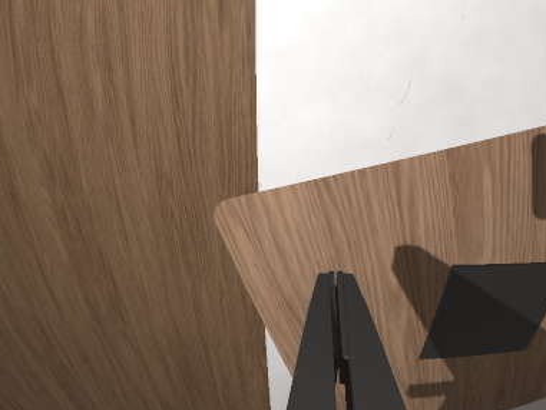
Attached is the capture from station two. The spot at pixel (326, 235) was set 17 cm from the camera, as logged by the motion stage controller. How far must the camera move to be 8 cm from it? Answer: 9 cm.
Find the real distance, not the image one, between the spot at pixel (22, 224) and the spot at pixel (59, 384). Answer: Roughly 69.7 cm.
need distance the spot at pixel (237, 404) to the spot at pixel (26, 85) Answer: Roughly 98 cm.
